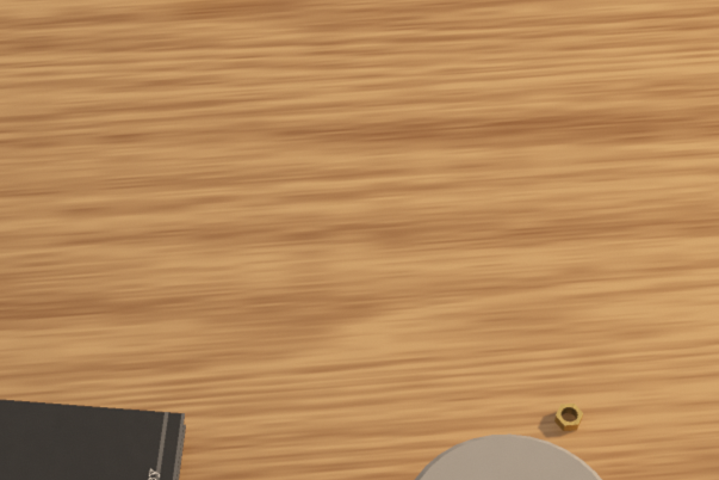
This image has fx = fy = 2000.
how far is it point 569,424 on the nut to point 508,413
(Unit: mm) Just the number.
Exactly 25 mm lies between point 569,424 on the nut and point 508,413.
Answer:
25
